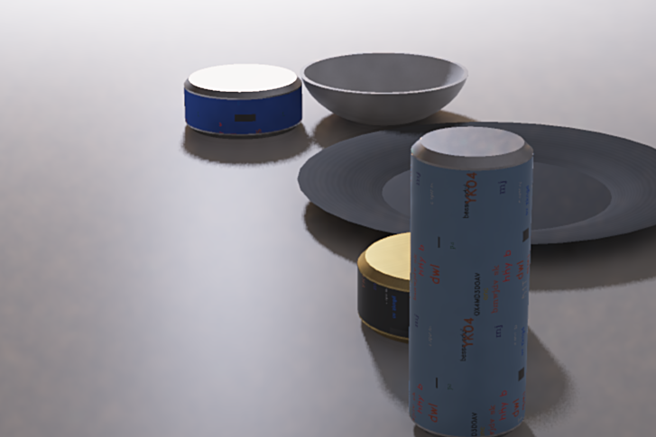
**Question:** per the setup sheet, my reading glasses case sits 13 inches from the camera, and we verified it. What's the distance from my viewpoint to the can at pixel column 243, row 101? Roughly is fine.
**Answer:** about 48 inches

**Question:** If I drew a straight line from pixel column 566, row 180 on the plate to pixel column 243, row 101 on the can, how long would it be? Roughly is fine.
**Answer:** about 9 inches

